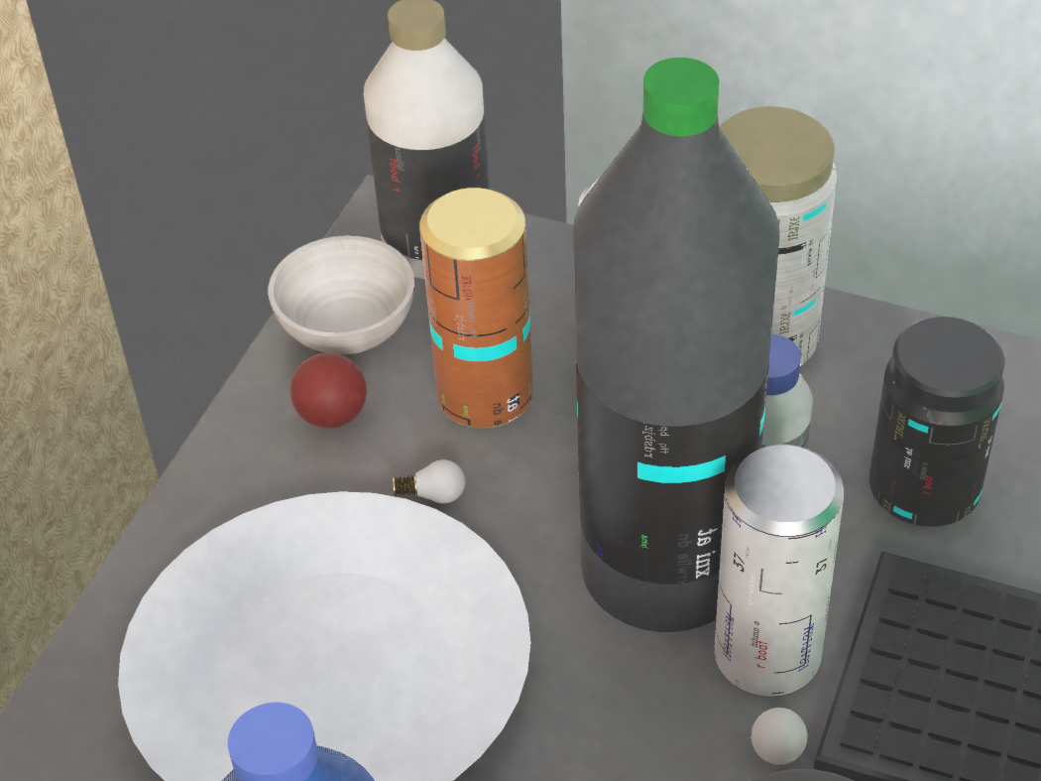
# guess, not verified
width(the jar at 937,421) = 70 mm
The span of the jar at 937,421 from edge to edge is 58 mm.
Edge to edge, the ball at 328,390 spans 40 mm.
